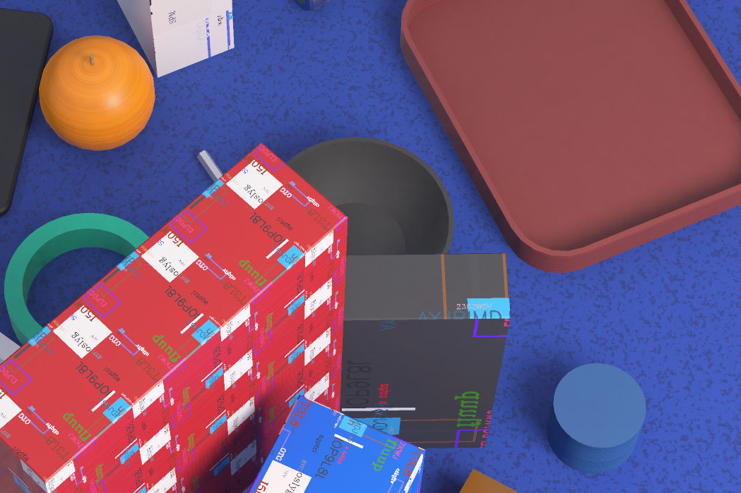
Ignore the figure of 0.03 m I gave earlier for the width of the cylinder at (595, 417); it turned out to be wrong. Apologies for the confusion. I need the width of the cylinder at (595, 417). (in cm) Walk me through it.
Distance ≈ 122.7 cm
Endpoints: (551, 406), (640, 430)
Apparent size = √((640 - 551)² + (430 - 406)²) = 92 px
Focal length ≈ 2130 px
True size = distance · apparent size / focal length = 122.7 · 92 / 2130 = 5.3 cm
